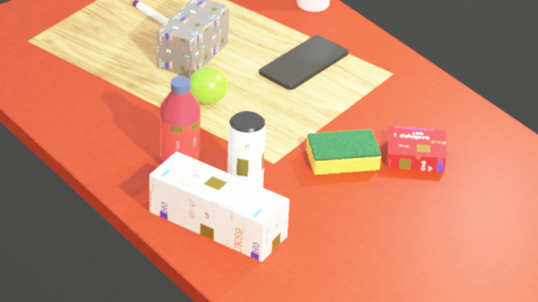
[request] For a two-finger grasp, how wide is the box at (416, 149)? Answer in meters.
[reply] 0.09 meters
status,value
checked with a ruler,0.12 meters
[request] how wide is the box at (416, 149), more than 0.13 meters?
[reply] Nope
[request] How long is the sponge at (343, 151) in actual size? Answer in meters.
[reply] 0.15 meters
